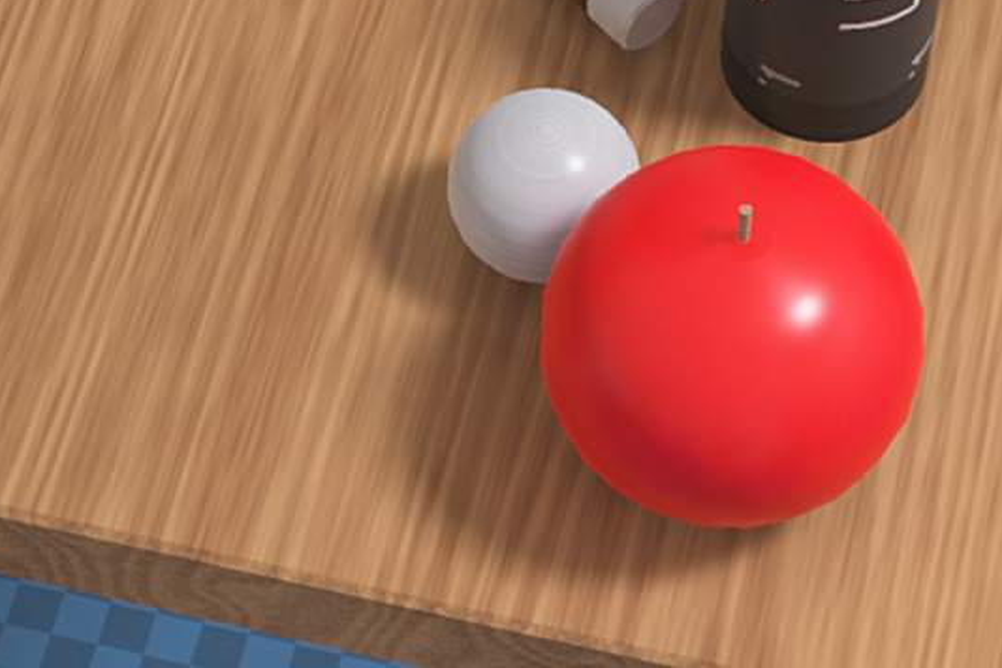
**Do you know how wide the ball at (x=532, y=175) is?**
4.1 centimetres.

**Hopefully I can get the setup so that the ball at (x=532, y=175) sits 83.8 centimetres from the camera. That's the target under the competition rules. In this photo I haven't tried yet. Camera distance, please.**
88.4 centimetres.

